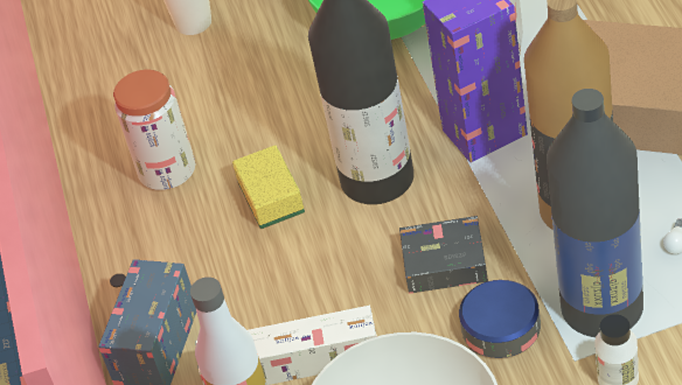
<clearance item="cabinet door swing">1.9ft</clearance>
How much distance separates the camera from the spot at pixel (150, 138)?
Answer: about 6.7ft
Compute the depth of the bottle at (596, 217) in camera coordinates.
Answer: about 5.7ft
